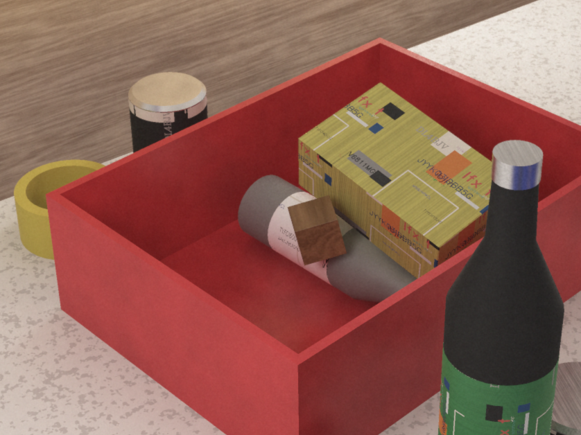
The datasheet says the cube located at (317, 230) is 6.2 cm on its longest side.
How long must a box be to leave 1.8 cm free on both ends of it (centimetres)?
It works out to 9.8 cm.
